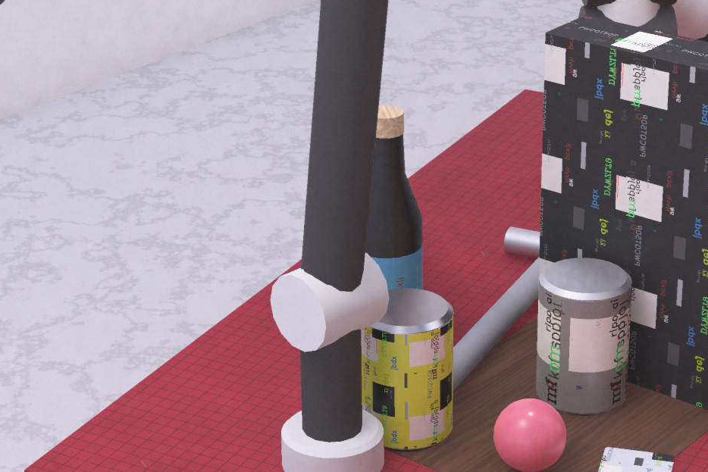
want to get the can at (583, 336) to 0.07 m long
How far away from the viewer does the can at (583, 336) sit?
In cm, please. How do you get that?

Physical span: about 12.7 cm
Opposite edges: (579, 415), (586, 258)
Span in pixels = sqrt((586 - 579)^2 + (415 - 258)^2) = 157 px
Focal length: about 1880 px
Depth = focal length * physical span / span in pixels = 1880 * 12.7 / 157 = 152.1 cm
